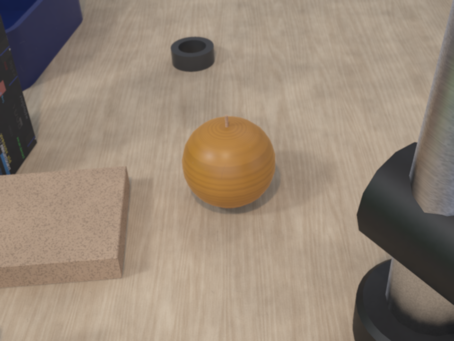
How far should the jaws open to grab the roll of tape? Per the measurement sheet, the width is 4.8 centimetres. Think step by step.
True span ≈ 4.8 cm, as given
No estimate is needed, so the answer is 4.8 cm.
